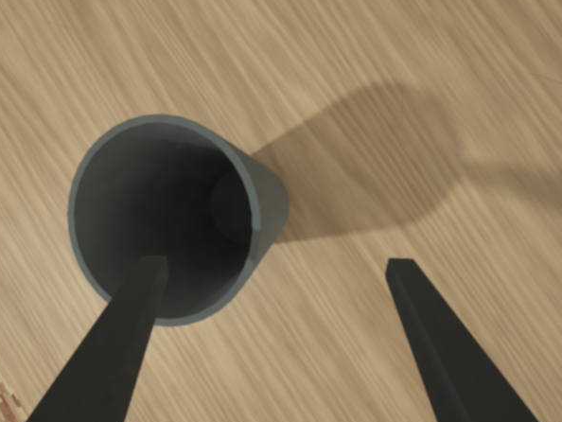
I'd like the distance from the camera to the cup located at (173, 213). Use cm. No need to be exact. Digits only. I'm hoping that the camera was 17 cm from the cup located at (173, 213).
21
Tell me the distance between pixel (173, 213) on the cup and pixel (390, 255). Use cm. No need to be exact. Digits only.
13
